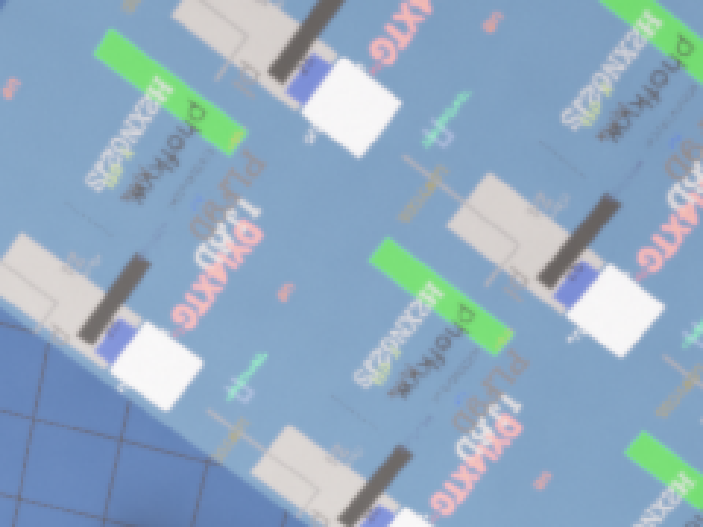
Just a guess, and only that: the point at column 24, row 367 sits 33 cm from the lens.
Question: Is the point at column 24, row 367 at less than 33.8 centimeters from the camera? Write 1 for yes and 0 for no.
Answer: 1

